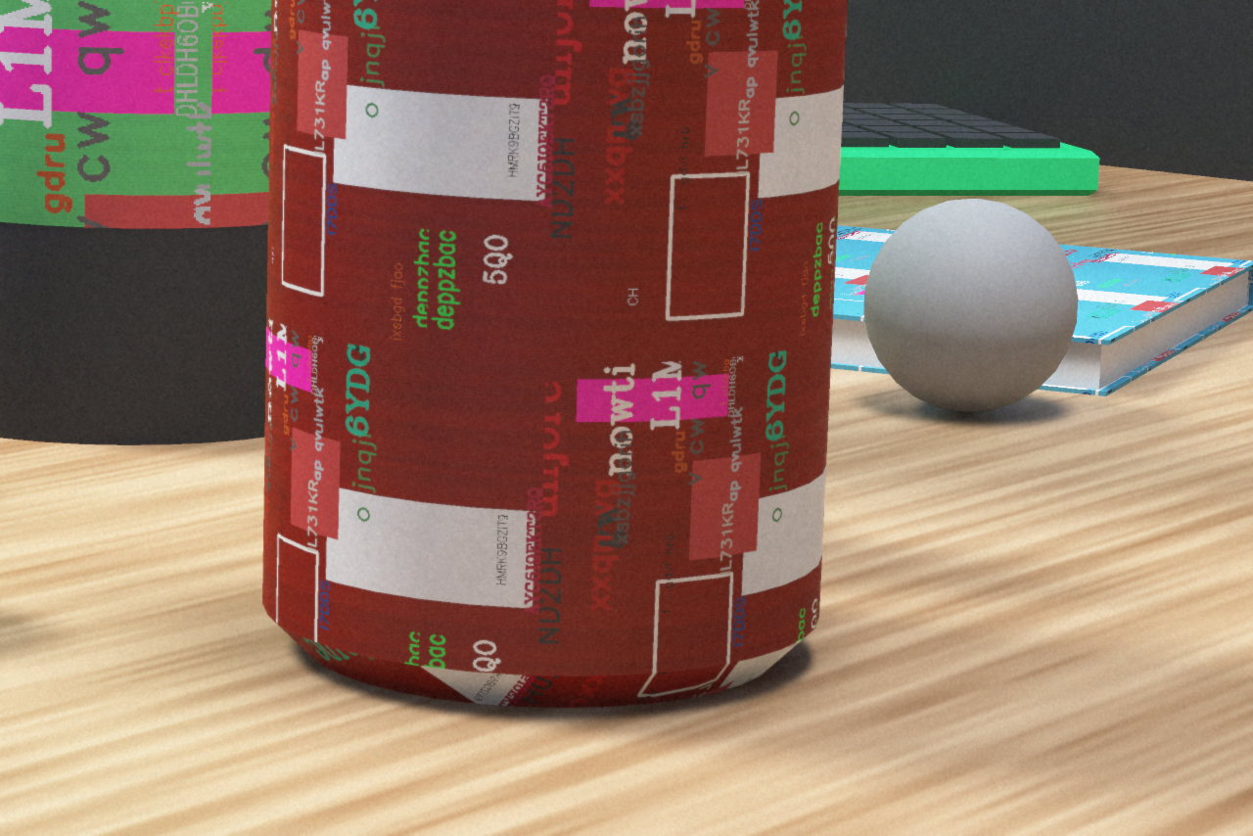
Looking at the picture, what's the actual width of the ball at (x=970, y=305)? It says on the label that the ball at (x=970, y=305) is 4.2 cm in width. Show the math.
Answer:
Real span = 4.2 cm (given)
So the width is 4.2 cm.
